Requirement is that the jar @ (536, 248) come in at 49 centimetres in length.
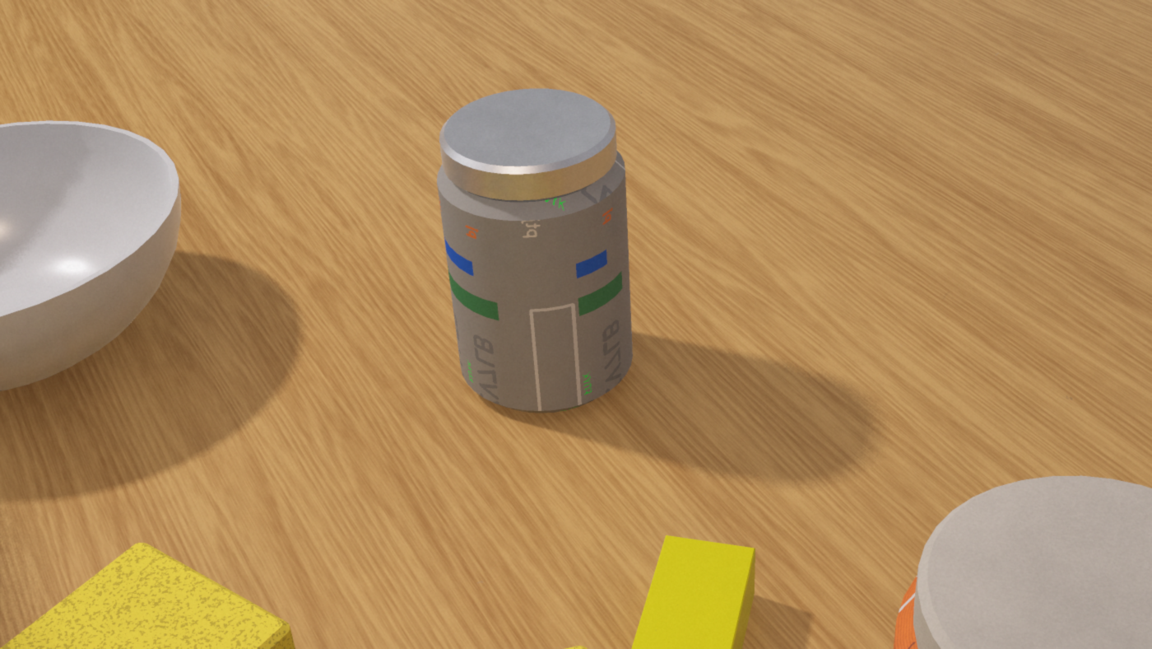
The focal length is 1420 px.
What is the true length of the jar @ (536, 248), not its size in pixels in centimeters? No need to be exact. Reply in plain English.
About 13 centimetres.

